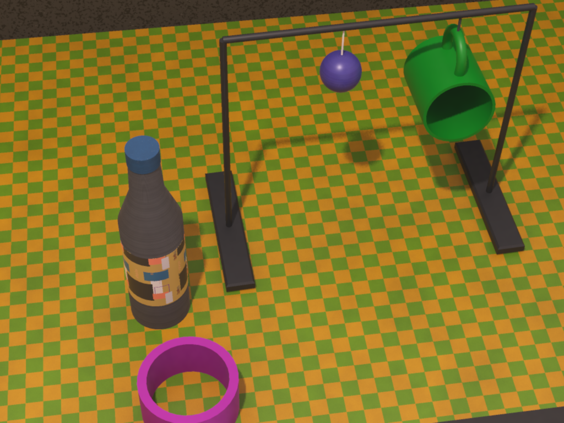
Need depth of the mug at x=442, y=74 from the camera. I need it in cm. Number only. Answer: 102.2
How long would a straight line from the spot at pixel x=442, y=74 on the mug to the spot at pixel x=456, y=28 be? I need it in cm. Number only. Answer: 4.5
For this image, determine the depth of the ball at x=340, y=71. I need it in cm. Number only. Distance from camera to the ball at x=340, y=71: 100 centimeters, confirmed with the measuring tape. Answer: 100
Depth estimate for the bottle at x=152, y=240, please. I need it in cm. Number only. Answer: 98.2
